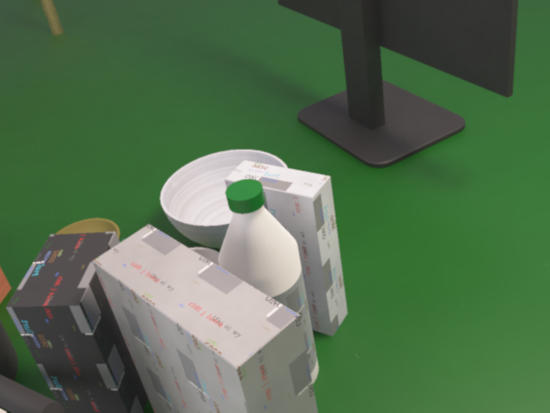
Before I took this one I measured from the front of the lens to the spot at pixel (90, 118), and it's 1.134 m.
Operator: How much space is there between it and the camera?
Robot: 1.134 m
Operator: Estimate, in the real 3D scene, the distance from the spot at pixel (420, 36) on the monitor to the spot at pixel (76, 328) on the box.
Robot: 0.528 m
